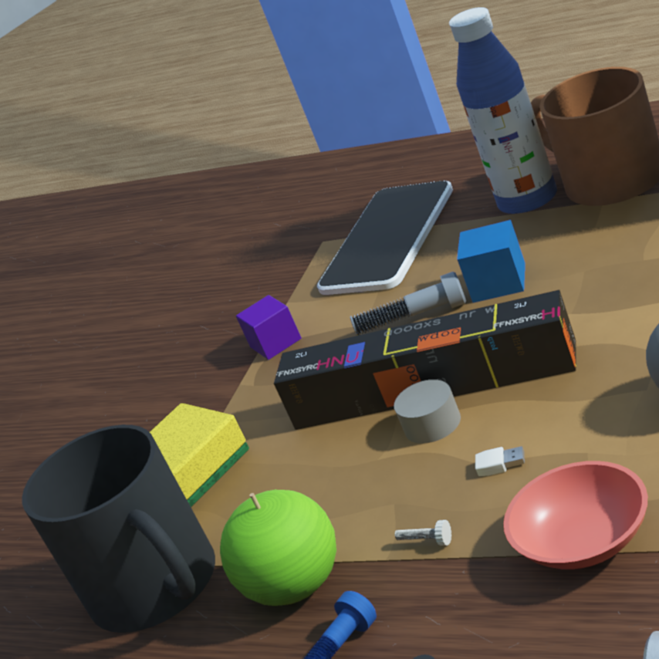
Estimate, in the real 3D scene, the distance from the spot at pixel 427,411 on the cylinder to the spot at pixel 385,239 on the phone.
Looks like 270mm.

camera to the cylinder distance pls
888mm, roughly.

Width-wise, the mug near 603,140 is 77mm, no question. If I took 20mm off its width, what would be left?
It works out to 57mm.

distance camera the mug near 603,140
That's 1036mm.

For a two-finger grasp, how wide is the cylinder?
37mm

